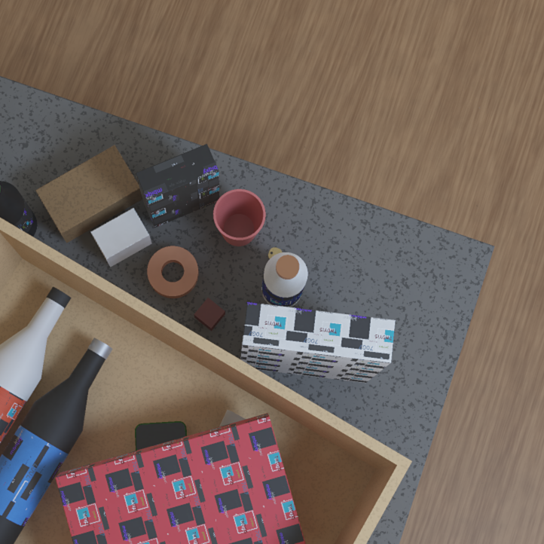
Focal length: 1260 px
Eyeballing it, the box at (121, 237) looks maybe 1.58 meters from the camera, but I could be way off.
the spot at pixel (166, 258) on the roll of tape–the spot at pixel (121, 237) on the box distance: 0.08 meters.
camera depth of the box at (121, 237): 1.72 meters.
